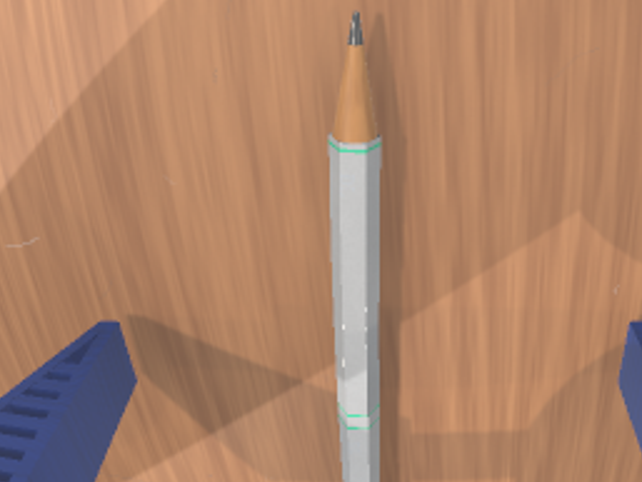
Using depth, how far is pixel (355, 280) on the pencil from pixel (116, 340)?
2 inches
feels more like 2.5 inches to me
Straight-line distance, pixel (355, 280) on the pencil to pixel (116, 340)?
2 inches
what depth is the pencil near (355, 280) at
4.6 inches
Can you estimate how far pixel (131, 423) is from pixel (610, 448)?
4.4 inches
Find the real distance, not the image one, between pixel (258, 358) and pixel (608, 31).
3.6 inches
